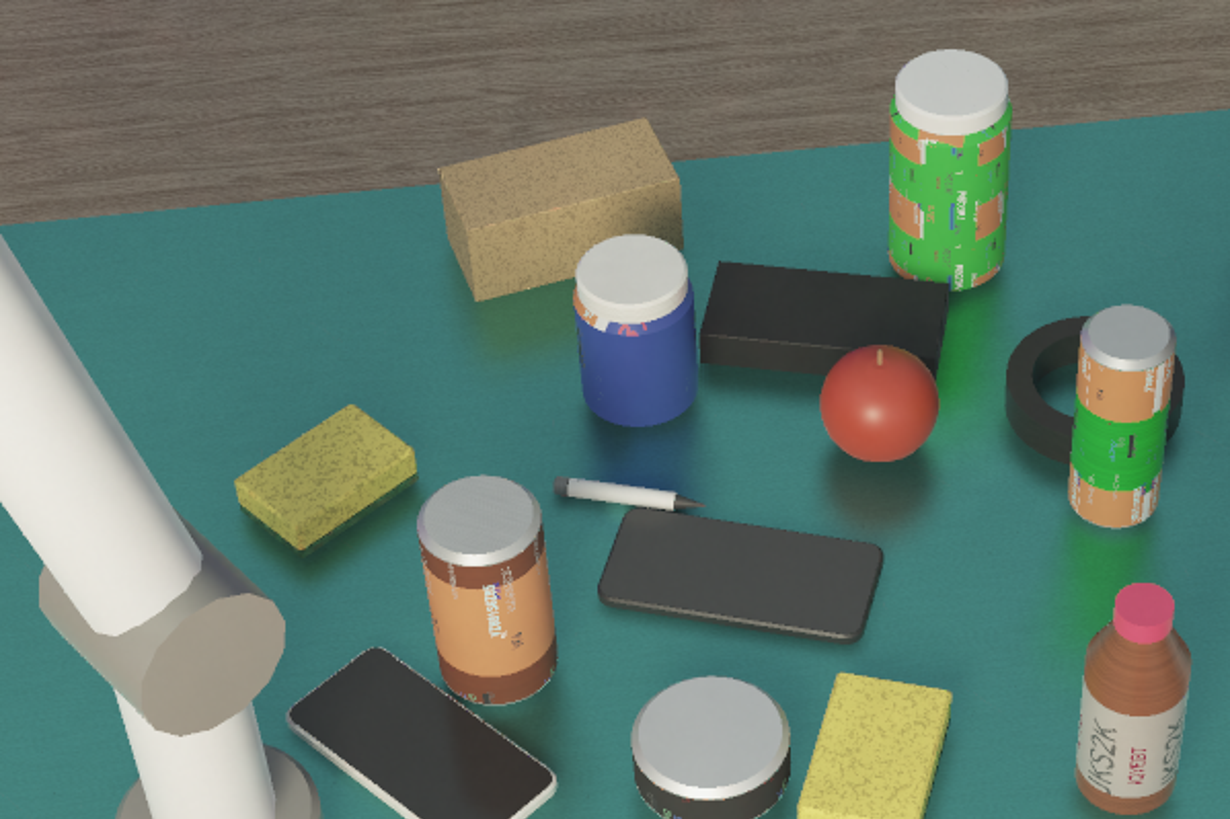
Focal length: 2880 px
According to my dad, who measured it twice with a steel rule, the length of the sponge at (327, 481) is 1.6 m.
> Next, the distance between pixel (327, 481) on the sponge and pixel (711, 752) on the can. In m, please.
~0.31 m
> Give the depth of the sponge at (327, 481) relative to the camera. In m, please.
~1.68 m
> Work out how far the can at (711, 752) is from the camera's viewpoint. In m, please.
~1.53 m
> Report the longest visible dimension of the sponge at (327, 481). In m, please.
I think there's been a mix-up: it looks like 0.09 m, not 1.6 m.
